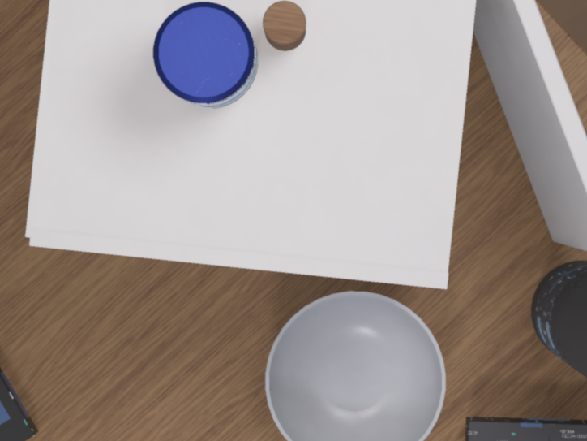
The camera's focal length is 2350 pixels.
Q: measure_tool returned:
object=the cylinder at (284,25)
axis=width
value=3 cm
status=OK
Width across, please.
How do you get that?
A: True span ≈ 3.0 cm, as given
No estimate is needed, so the answer is 3.0 cm.
